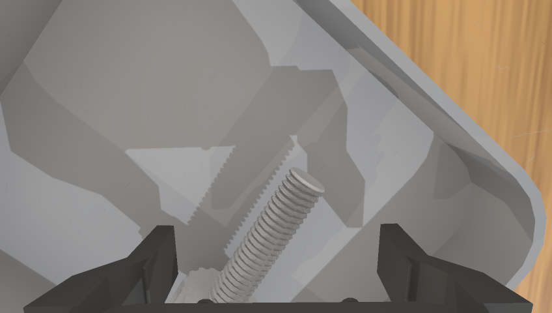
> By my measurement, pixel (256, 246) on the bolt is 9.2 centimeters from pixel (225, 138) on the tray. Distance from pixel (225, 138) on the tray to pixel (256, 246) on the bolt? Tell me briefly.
It comes to 9.2 centimeters.
